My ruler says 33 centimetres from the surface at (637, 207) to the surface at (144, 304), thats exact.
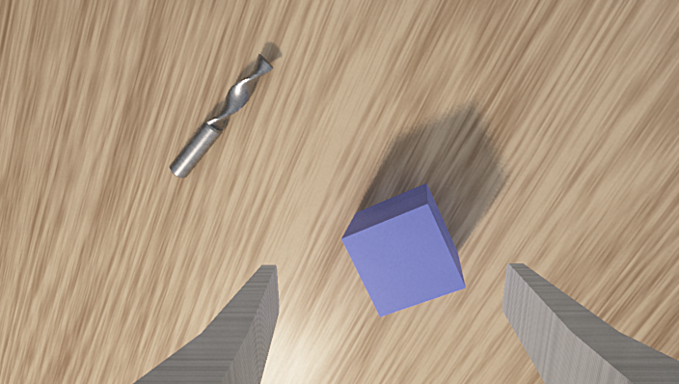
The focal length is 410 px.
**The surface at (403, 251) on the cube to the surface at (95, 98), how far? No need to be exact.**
22 centimetres

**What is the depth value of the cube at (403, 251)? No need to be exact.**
21 centimetres

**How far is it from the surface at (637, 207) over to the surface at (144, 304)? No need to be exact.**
33 centimetres

